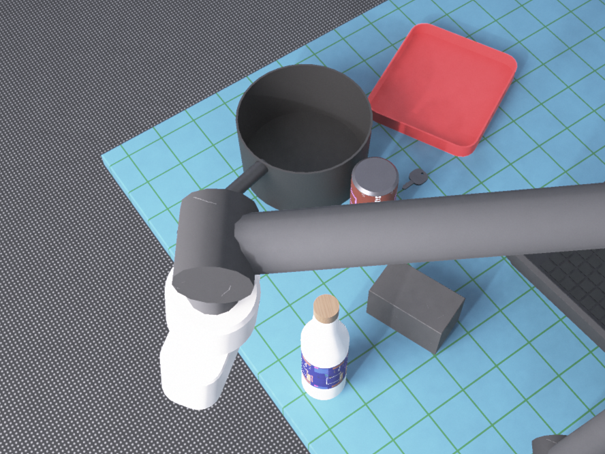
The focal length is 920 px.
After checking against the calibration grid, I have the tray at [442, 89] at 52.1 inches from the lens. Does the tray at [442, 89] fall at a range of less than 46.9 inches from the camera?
no
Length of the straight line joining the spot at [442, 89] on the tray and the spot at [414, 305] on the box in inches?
15.1
